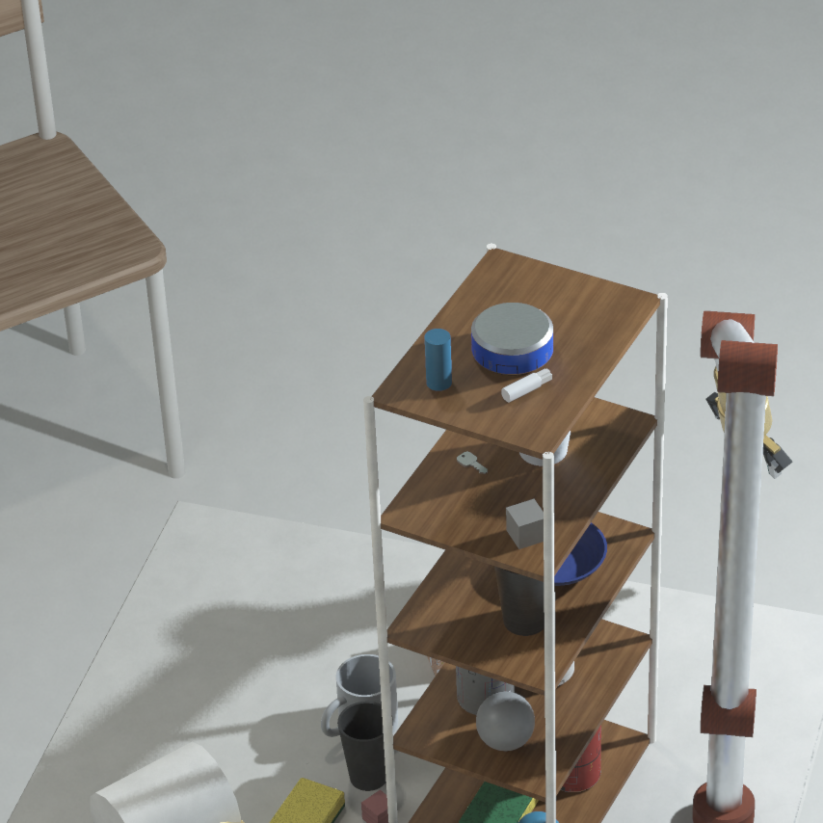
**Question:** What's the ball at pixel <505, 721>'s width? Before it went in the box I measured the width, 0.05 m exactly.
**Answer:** From what you told me, 0.05 m.

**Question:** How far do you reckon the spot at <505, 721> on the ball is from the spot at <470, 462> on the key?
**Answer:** 0.24 m

